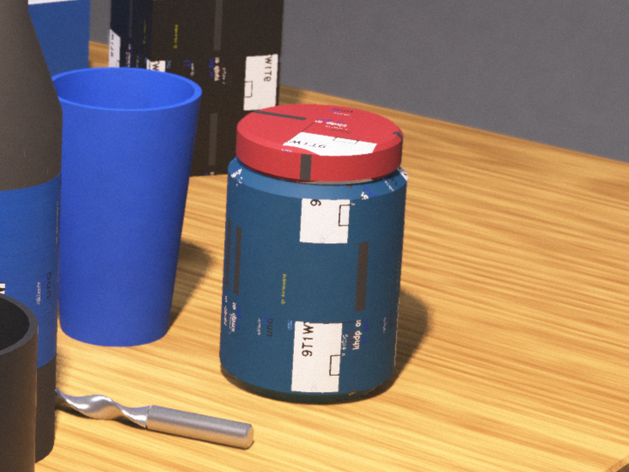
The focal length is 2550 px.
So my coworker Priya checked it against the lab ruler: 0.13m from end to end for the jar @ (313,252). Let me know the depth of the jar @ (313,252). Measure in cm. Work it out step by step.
Physical span = 13.0 cm (your figure)
Endpoints: (303, 402), (322, 105)
Span in the image = √((322 − 303)² + (402 − 105)²) = 298 px
Distance = focal length × physical span ÷ span in the image = 2550 × 13.0 ÷ 298 = 111.2 cm
